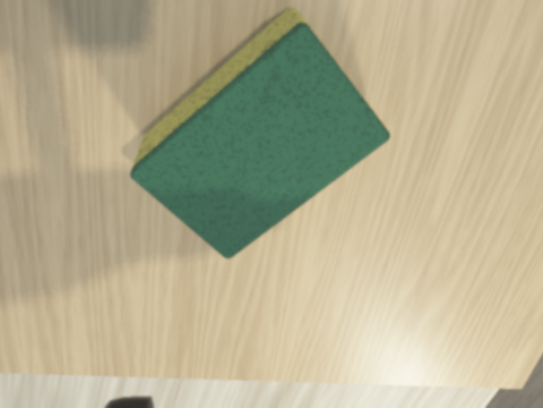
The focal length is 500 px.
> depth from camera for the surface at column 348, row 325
approx. 11.6 inches
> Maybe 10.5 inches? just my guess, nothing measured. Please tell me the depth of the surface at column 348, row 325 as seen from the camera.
approx. 11.6 inches
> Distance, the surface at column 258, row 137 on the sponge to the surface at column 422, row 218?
approx. 4.5 inches
